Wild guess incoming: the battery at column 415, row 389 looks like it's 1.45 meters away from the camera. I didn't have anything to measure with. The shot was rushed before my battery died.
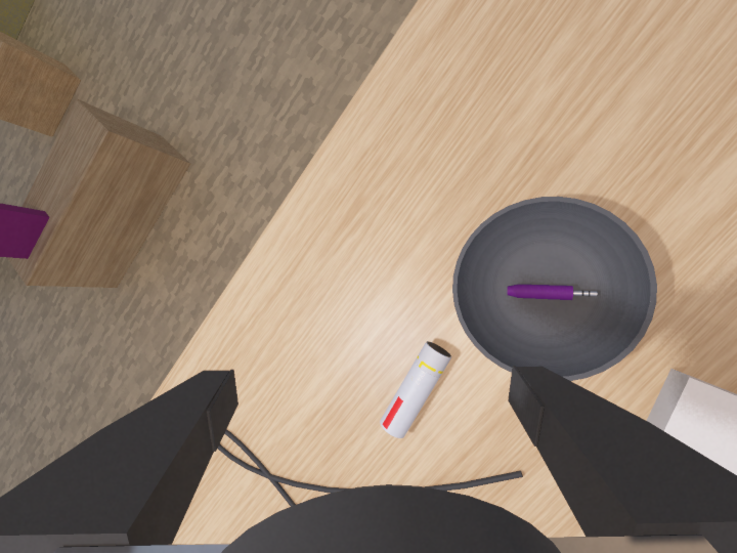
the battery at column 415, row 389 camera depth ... 0.27 meters
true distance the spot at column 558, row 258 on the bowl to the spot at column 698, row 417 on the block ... 0.11 meters
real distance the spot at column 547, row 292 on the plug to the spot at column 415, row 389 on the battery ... 0.11 meters
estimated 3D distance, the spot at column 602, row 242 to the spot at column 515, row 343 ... 0.08 meters
